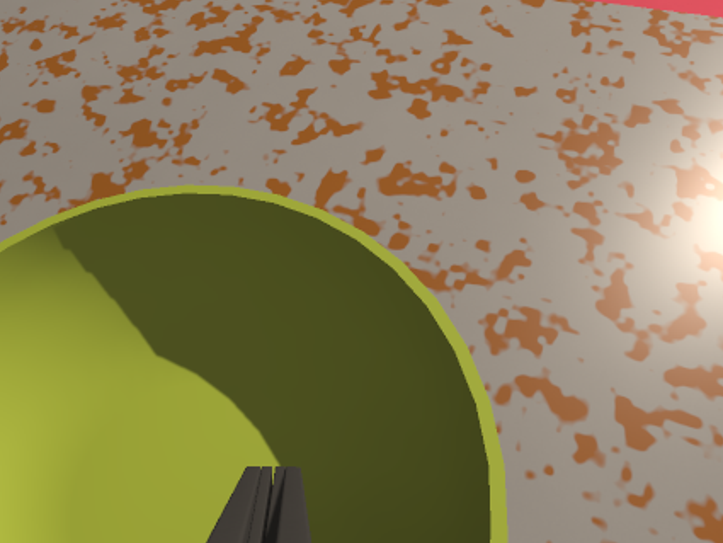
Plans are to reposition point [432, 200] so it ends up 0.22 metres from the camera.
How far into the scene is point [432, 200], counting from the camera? 0.193 metres
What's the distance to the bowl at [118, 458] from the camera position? 0.14 metres
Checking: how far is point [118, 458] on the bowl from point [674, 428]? 0.149 metres
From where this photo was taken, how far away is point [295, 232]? 0.147 metres
